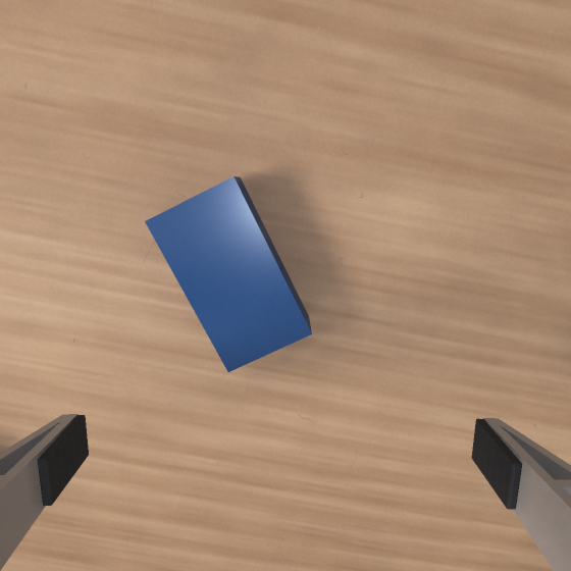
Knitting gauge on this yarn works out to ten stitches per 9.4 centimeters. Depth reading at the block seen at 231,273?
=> Around 12.8 centimeters
